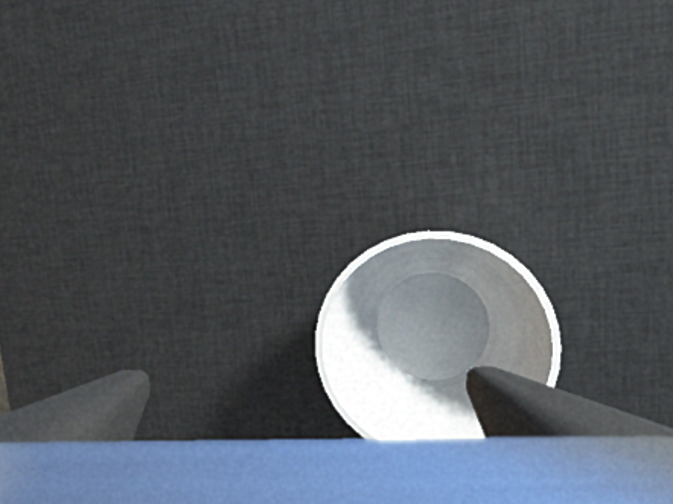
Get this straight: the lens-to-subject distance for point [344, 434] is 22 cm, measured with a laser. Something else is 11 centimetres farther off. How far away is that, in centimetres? 33 centimetres
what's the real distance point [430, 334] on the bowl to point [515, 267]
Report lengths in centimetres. roughly 4.6 centimetres
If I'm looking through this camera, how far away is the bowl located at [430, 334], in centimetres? roughly 20.7 centimetres
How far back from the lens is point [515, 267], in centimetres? roughly 17.3 centimetres
